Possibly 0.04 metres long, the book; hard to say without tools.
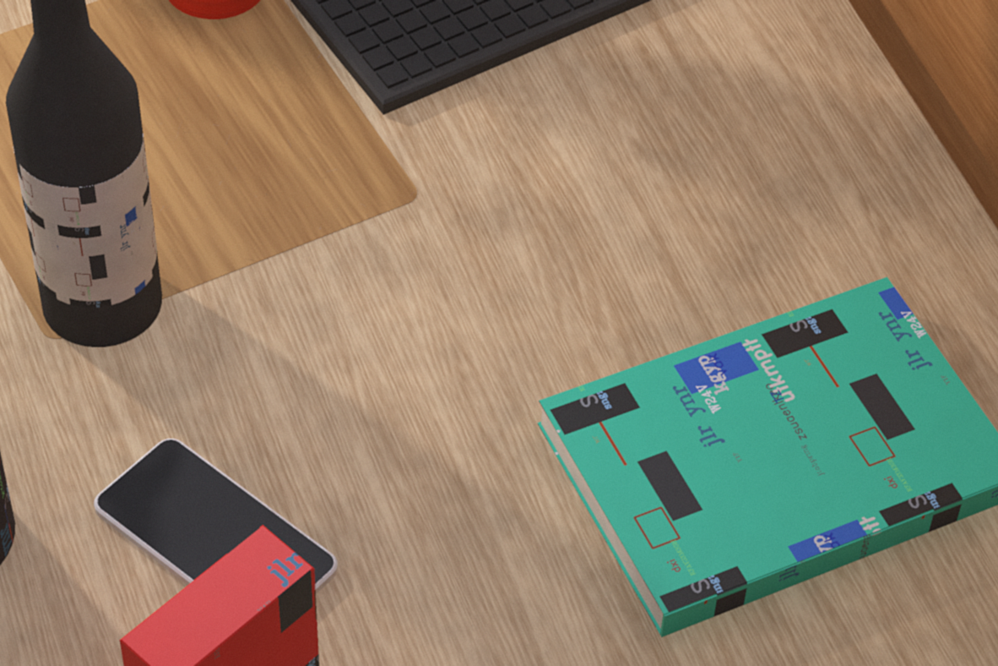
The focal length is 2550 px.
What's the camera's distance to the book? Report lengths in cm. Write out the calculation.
Actual span ≈ 25.0 cm
Endpoints: (594, 521), (958, 378)
Apparent span = sqrt((958 - 594)^2 + (521 - 378)^2) = 391 px
Distance = focal length * actual span / apparent span = 2550 * 25.0 / 391 = 163.0 cm
